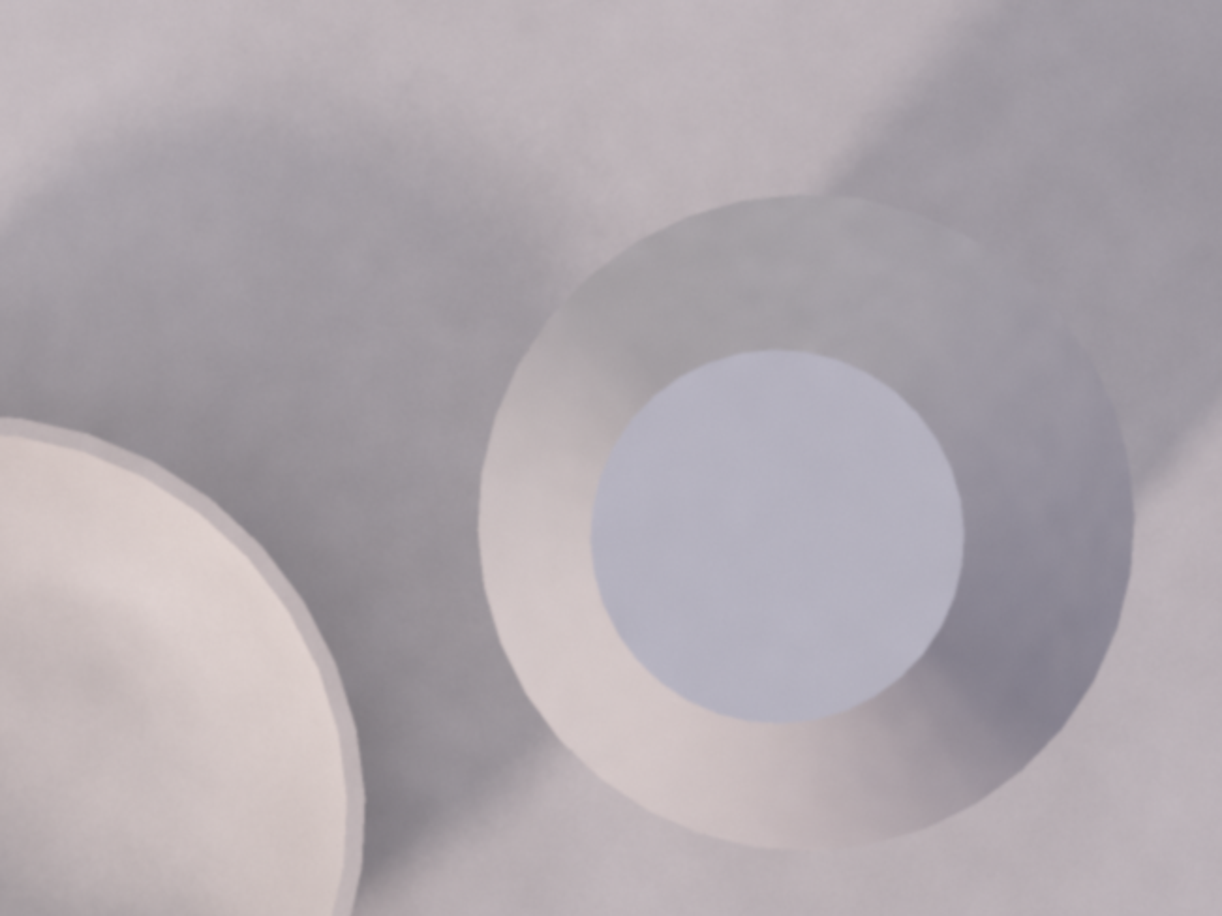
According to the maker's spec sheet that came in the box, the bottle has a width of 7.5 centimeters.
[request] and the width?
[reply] 7.5 centimeters
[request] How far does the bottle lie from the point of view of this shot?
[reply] about 26.1 centimeters
